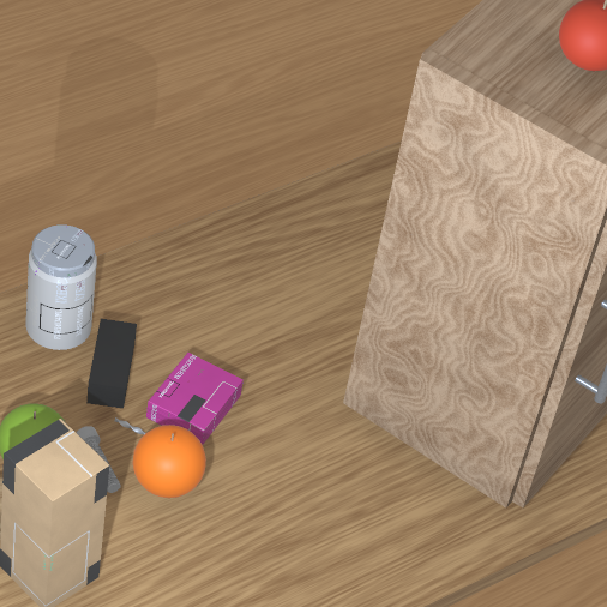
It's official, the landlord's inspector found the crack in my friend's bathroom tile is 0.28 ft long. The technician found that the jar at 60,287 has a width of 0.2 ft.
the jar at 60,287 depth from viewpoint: 6.6 ft
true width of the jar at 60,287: 0.2 ft
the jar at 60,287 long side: 0.4 ft
